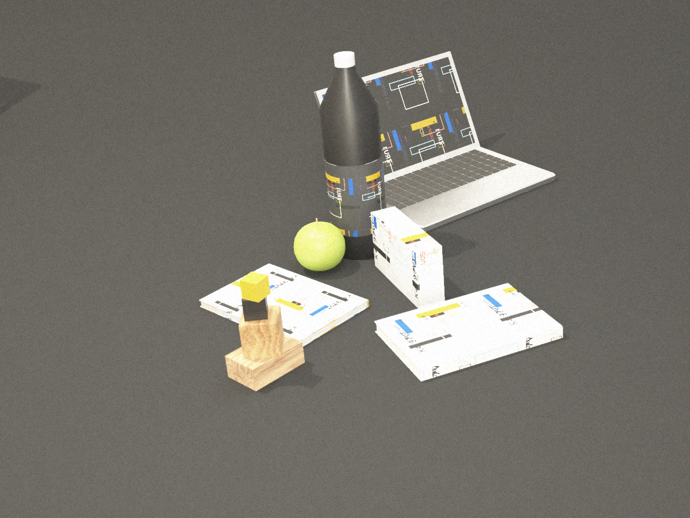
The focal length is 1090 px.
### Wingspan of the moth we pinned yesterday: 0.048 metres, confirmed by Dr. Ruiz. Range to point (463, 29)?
about 2.82 metres

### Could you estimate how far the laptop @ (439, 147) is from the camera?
about 1.98 metres

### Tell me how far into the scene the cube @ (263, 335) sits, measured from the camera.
about 1.36 metres

